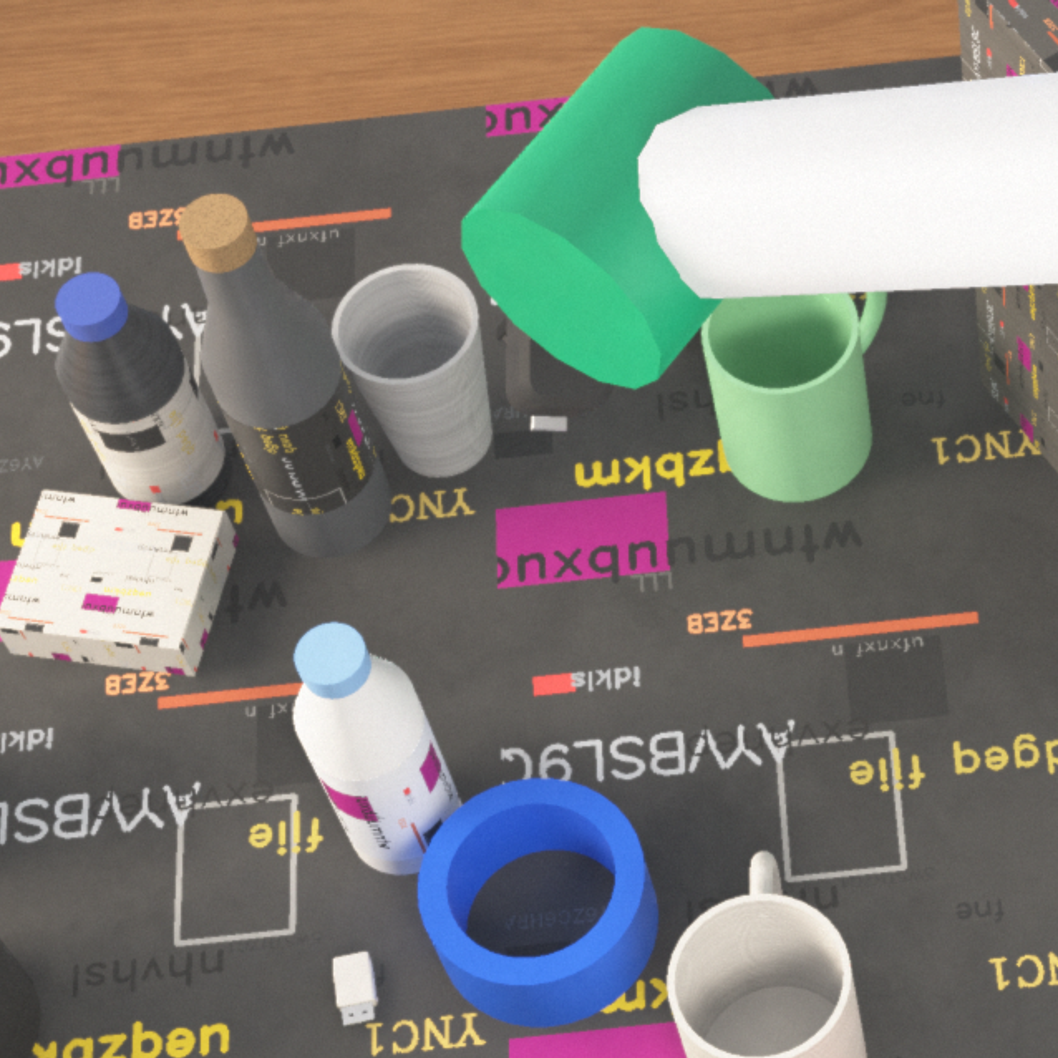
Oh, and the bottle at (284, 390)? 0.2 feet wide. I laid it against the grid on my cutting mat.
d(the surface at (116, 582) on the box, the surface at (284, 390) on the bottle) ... 0.5 feet
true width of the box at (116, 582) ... 0.3 feet
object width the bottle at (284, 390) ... 0.2 feet
